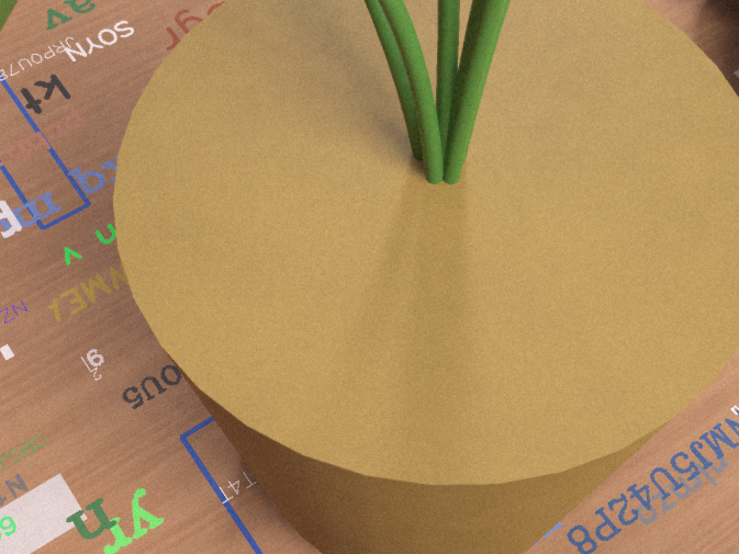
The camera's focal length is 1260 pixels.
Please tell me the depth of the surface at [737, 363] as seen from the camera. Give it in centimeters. The depth is 38 centimetres.
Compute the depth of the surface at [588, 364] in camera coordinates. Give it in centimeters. Roughly 24 centimetres from the viewpoint.
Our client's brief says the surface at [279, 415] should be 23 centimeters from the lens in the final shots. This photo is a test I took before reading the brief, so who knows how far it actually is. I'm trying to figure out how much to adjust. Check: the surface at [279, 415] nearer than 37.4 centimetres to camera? yes
